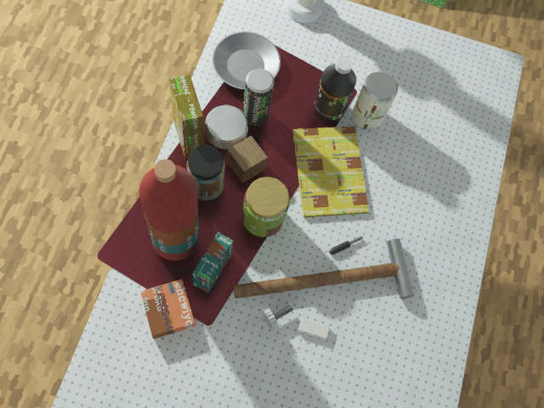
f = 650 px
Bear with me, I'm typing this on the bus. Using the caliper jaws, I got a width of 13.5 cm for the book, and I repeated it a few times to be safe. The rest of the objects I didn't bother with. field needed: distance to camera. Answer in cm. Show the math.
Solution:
Real size ≈ 13.5 cm (from the question)
Opposite edges: (298, 175), (361, 167)
Size in pixels = √((361 − 298)² + (175 − 167)²) = 64 px
Depth = focal length × real size / size in pixels = 650 × 13.5 / 64 = 137.1 cm
